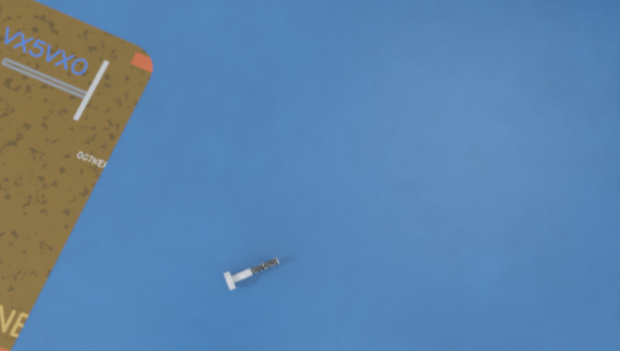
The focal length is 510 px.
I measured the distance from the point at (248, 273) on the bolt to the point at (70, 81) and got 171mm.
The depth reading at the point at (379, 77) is 375mm.
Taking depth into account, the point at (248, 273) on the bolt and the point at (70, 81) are 171mm apart.
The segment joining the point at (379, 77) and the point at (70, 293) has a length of 252mm.
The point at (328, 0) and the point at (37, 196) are 239mm apart.
